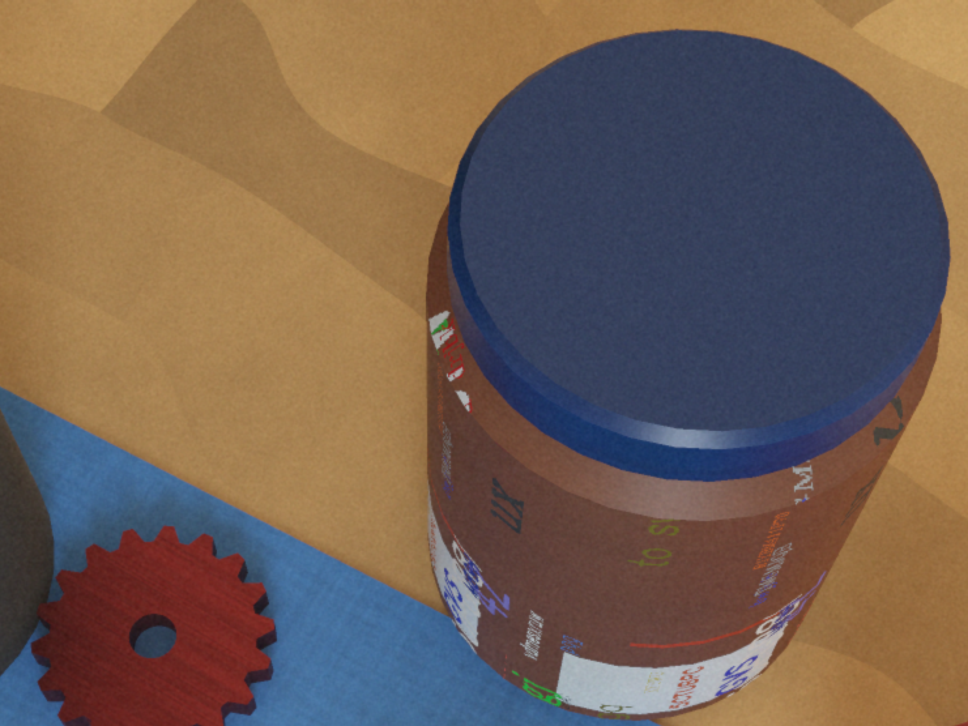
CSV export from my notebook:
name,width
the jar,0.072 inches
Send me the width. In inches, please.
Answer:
About 3.2 inches, going by the photo. Is 0.072 inches a typo?
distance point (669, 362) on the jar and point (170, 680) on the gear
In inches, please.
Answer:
Roughly 5.9 inches.
